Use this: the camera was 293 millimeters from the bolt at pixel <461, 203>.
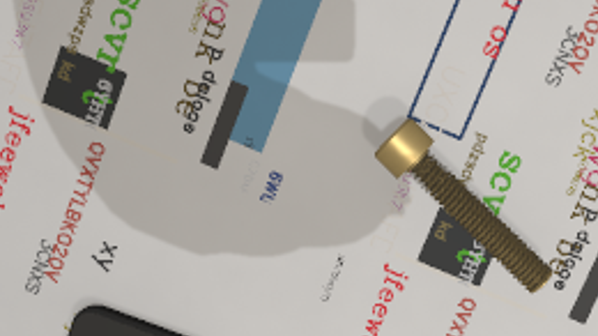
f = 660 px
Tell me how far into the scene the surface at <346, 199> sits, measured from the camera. About 323 millimeters
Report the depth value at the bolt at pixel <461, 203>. 293 millimeters
